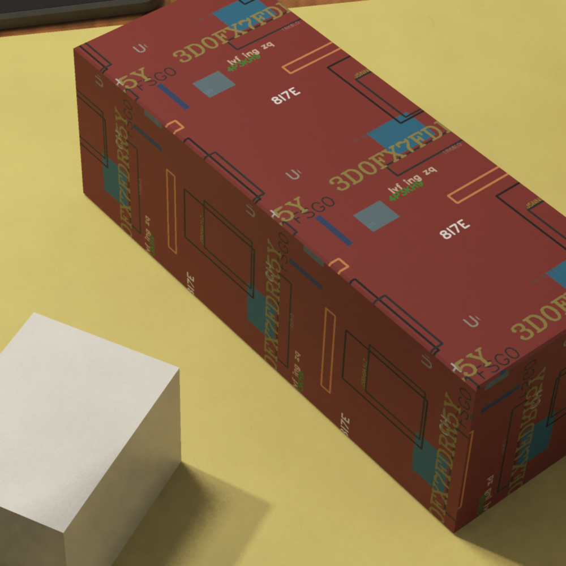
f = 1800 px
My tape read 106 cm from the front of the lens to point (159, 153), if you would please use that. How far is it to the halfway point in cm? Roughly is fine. 53 cm.
